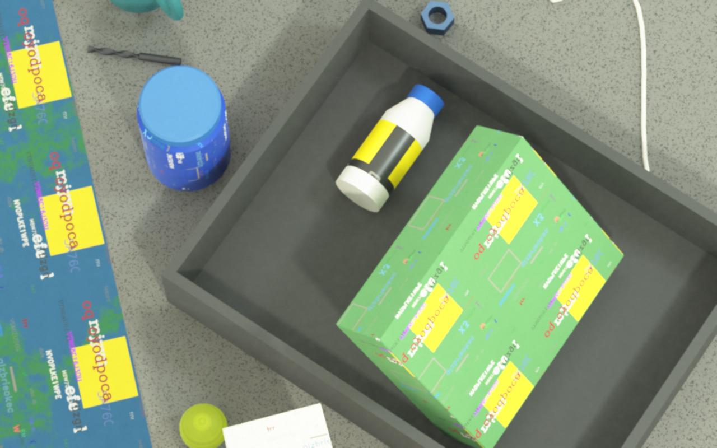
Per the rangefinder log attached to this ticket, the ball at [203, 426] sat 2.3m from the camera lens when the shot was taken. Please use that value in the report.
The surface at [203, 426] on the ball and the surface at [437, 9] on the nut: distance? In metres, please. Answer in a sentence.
The Euclidean distance from the surface at [203, 426] on the ball to the surface at [437, 9] on the nut measures 0.43m.
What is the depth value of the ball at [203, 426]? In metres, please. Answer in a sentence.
The z-distance from the camera to the ball at [203, 426] is 2.3m.
